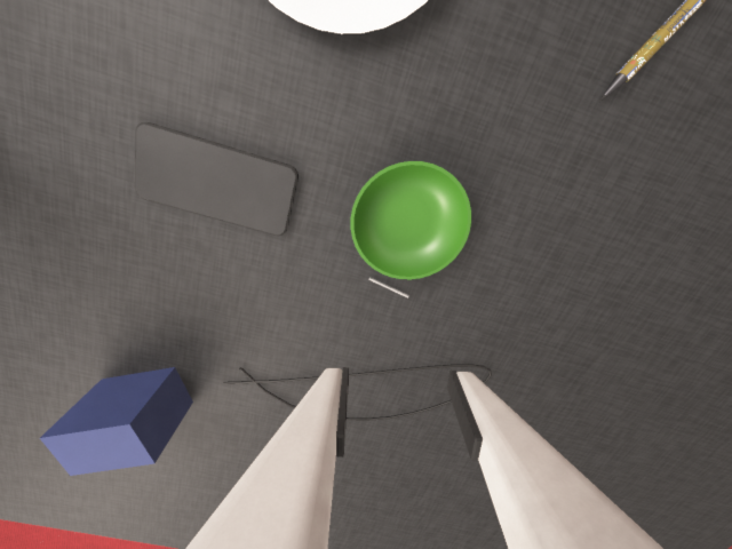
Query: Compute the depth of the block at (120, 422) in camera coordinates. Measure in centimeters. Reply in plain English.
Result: It's 32 centimeters away.
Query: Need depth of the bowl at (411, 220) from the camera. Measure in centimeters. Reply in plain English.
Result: Depth: 31.9 centimeters.
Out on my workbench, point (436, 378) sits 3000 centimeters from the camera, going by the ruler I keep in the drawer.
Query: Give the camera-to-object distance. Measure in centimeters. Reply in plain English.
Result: That 3000 centimeters doesn't fit this picture. I'd estimate 40.1 centimeters.
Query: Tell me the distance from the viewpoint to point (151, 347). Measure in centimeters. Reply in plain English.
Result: The camera is 38 centimeters from point (151, 347).
